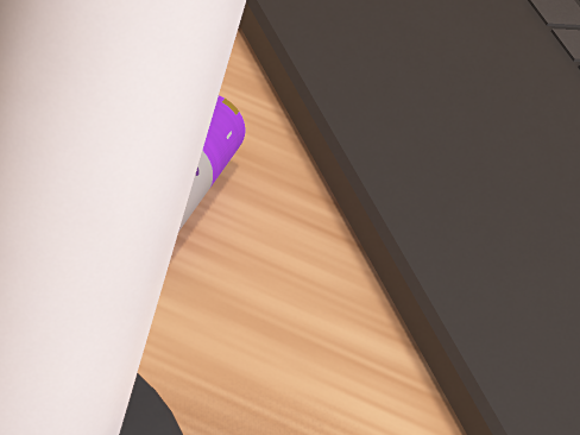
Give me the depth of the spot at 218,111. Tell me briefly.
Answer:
Looks like 545 mm.
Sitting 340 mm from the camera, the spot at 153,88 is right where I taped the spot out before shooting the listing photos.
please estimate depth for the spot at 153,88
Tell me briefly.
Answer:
That's 340 mm.
